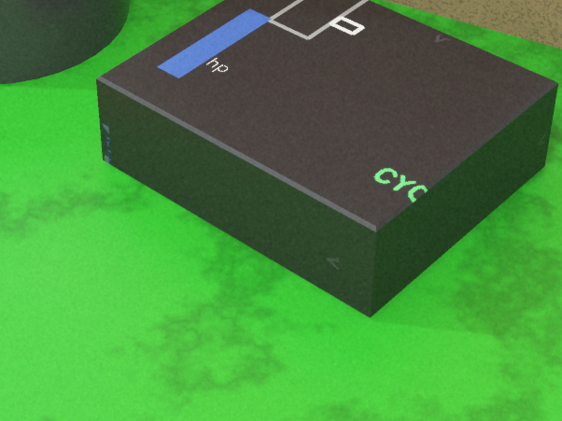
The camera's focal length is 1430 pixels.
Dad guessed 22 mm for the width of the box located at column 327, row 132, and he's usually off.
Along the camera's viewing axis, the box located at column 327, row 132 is 333 mm out.
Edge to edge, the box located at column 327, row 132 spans 91 mm.
